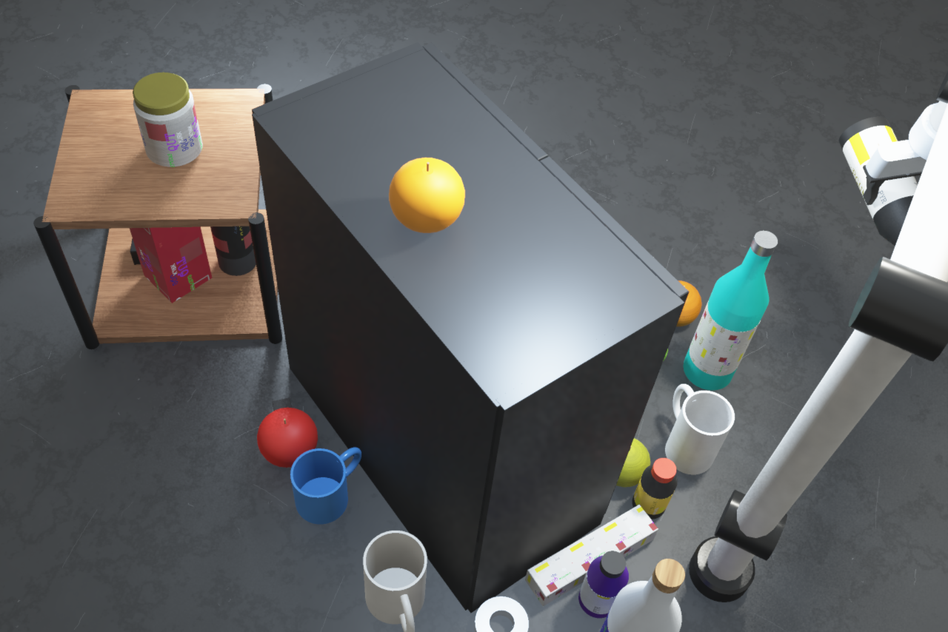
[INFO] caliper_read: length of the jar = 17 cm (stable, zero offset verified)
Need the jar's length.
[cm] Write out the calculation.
Actual size = 17.0 cm, as given
There's nothing to calculate: the length is 17.0 cm.
